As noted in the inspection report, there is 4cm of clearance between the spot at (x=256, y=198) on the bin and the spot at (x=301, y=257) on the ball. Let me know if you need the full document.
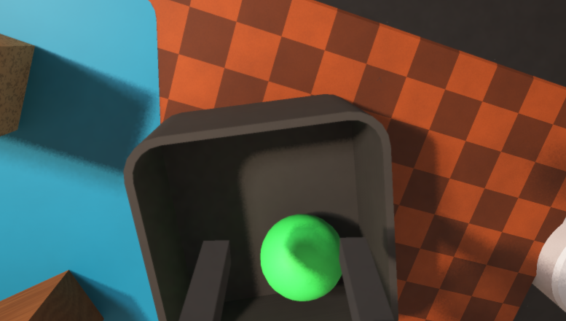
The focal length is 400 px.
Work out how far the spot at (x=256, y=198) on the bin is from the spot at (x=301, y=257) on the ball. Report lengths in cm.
4 centimetres
